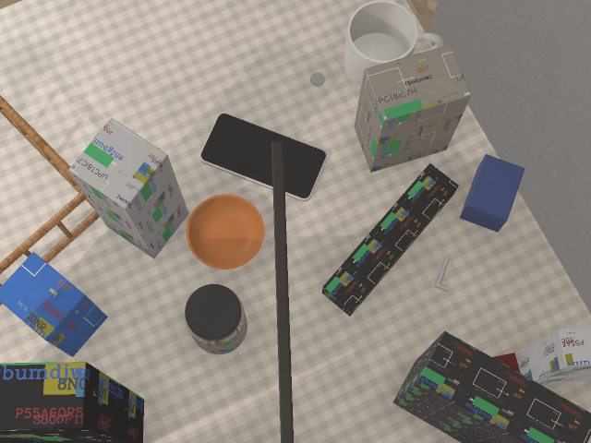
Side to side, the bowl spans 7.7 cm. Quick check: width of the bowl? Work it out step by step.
True span = 7.7 cm (as stated)
Answer: 7.7 cm
